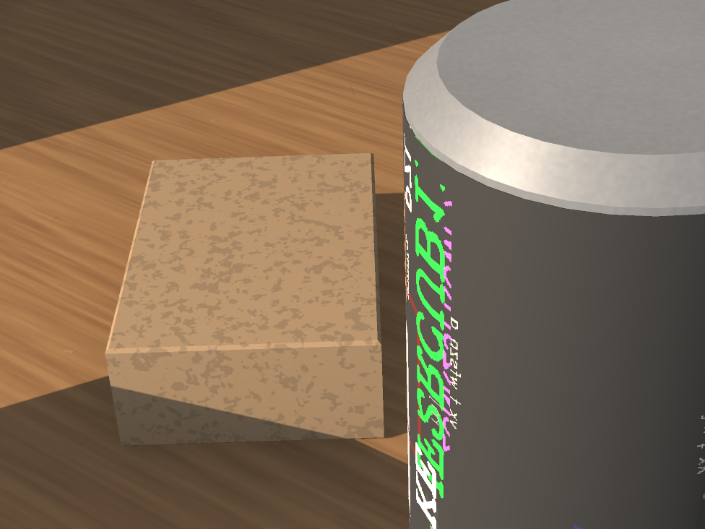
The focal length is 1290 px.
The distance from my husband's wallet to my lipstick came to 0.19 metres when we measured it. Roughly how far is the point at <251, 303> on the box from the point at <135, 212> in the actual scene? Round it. approximately 0.1 metres
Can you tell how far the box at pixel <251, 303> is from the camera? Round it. approximately 0.29 metres
